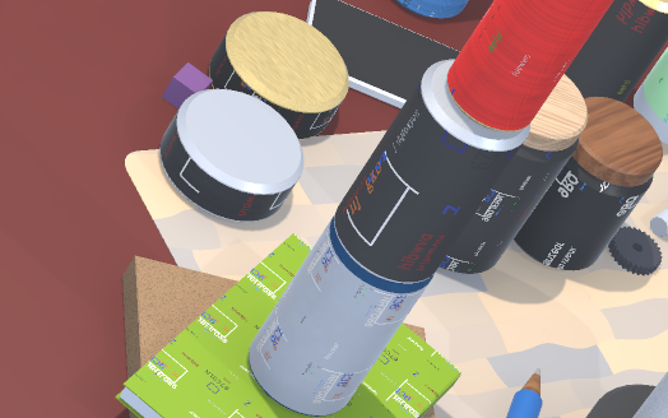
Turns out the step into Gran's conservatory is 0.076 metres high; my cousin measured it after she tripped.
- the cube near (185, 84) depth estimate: 2.5 metres
